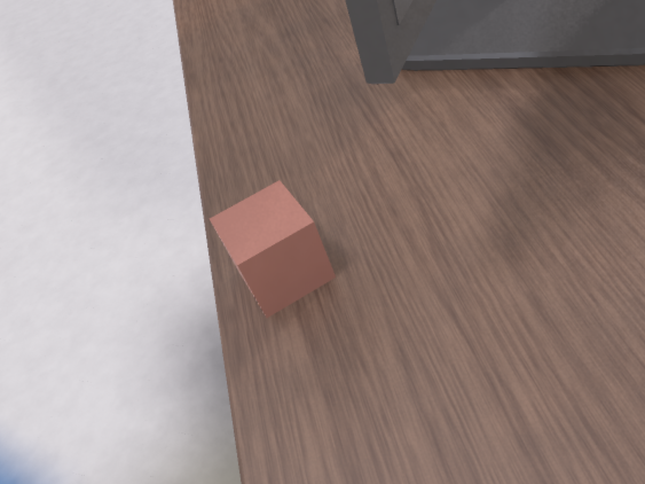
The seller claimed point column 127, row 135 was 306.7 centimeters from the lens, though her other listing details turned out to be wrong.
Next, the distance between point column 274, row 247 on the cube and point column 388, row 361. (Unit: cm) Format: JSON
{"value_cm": 6.2}

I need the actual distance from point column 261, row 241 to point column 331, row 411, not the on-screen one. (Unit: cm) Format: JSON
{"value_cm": 7}

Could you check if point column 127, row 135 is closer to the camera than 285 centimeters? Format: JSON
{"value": true}

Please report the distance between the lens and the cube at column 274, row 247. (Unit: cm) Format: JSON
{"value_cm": 24.1}

